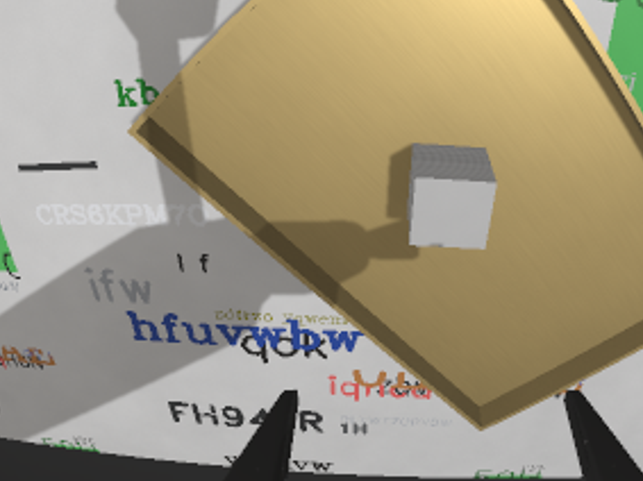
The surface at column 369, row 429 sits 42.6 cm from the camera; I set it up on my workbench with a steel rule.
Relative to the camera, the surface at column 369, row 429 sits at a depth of 42.6 cm.
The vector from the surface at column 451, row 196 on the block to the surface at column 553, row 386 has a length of 17.8 cm.
